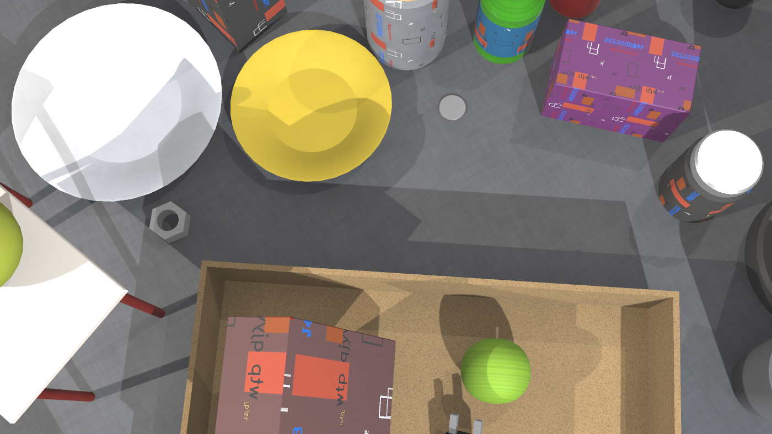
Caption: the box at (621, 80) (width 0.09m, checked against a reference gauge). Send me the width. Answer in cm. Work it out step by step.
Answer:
Actual span ≈ 9.0 cm (from the question)
So the width is 9.0 cm.
